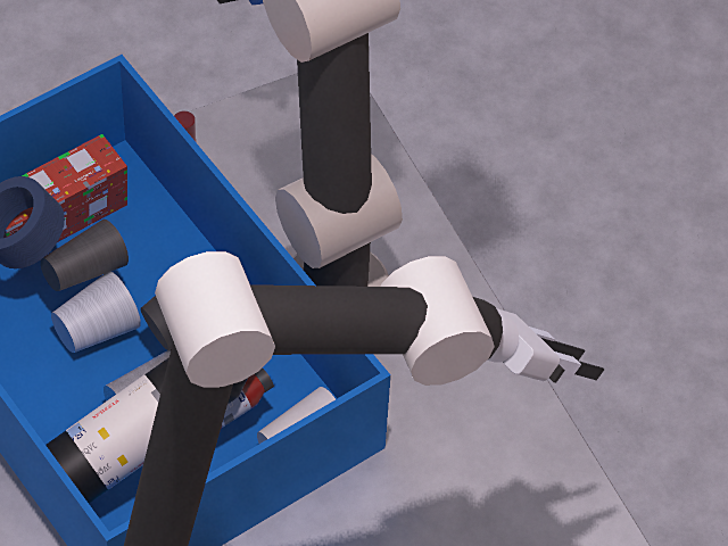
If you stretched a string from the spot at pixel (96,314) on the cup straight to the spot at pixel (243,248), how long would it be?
~0.21 m
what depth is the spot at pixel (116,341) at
~3.25 m
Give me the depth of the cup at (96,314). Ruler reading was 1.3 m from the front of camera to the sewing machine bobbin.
~3.18 m
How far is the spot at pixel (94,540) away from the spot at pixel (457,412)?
~0.52 m
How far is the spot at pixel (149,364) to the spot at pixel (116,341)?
~0.11 m
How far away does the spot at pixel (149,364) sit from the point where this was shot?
~3.15 m
